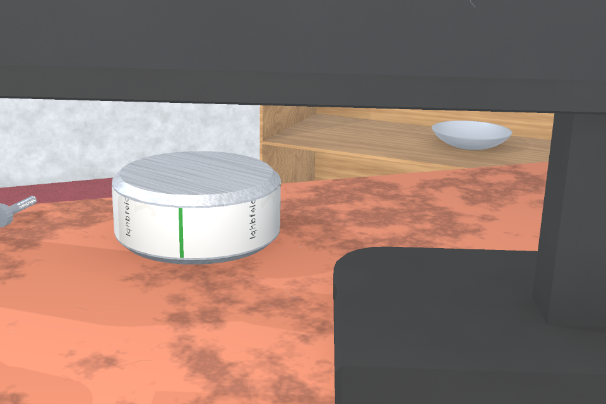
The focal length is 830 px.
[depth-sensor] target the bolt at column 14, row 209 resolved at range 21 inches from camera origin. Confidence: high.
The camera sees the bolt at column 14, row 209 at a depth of 21 inches.
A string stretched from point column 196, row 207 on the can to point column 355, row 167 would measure 67.5 inches.
